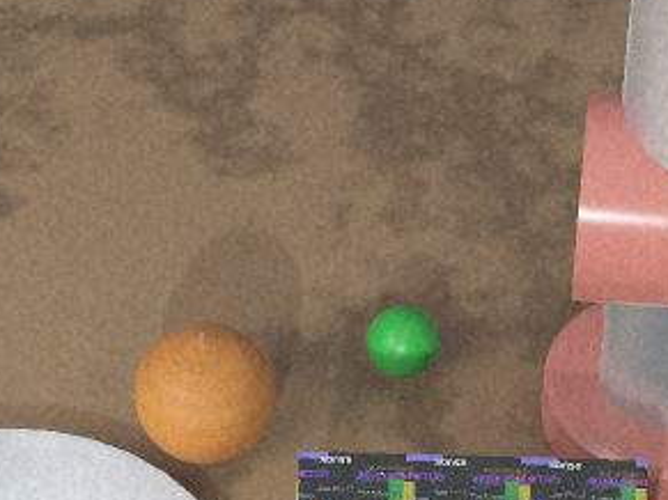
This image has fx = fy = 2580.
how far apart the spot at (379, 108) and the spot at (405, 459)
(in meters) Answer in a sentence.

Between the spot at (379, 108) and the spot at (405, 459), the distance is 0.4 meters.

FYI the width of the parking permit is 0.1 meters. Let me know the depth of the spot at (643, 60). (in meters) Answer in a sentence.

Along the camera's viewing axis, the spot at (643, 60) is 1.2 meters out.

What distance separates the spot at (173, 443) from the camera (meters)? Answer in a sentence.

The camera is separated from the spot at (173, 443) by 1.4 meters.

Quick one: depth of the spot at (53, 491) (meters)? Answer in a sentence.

Measured from the camera, the spot at (53, 491) is 1.4 meters away.

